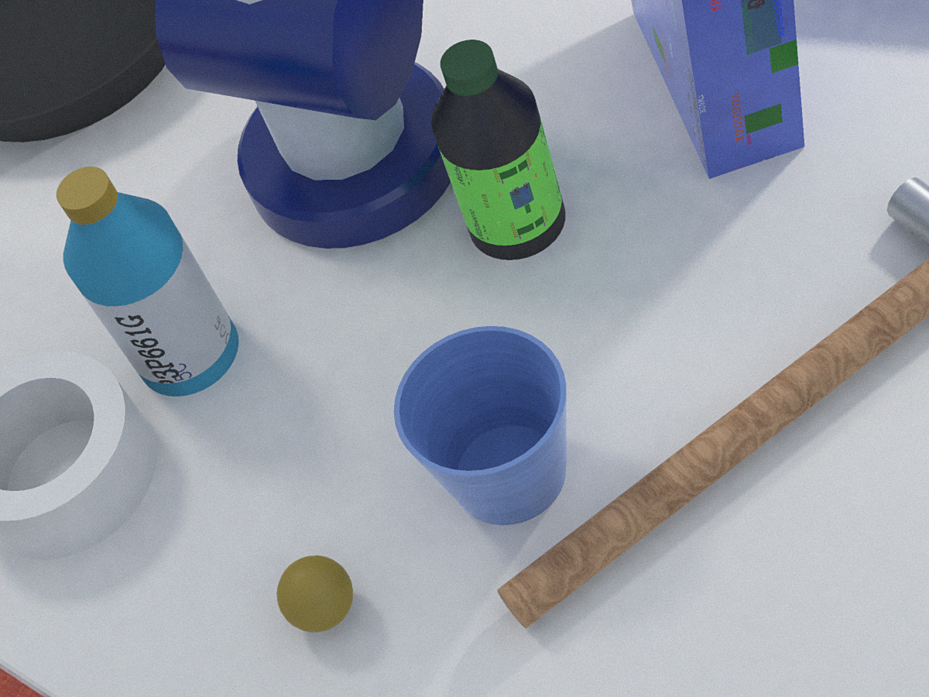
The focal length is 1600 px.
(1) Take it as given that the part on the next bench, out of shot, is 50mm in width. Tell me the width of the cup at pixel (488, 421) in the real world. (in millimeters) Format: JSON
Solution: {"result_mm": 88}
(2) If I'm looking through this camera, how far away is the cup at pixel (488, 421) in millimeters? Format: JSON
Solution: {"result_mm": 902}
